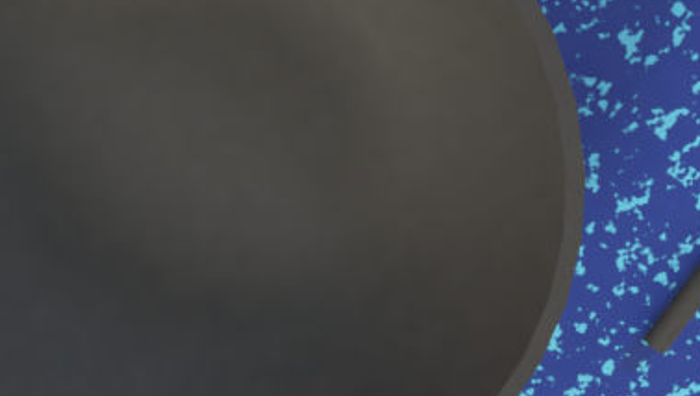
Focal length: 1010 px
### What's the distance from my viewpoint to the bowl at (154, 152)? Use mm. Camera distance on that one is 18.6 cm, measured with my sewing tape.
186 millimetres.

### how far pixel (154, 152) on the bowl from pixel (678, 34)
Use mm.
About 98 millimetres.

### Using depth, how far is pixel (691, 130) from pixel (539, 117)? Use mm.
About 45 millimetres.

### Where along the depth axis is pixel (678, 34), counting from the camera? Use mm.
About 179 millimetres.

